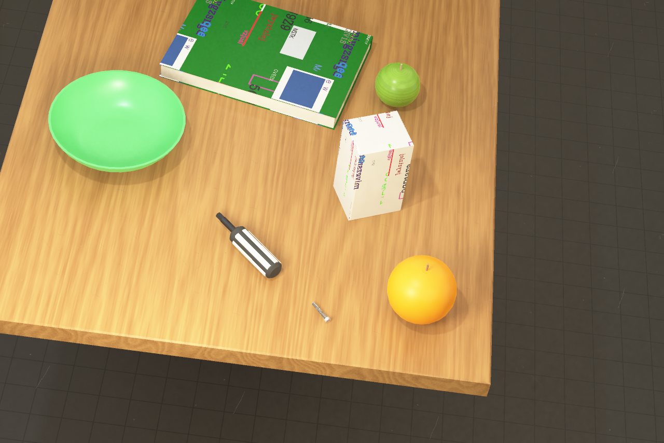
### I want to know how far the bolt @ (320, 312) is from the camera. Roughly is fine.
Approx. 1.8 m

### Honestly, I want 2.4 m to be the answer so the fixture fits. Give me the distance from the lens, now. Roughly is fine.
Approx. 1.8 m

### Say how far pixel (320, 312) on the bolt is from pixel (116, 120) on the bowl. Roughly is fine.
Approx. 0.4 m

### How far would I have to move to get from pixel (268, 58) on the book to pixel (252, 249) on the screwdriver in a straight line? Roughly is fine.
Approx. 0.3 m

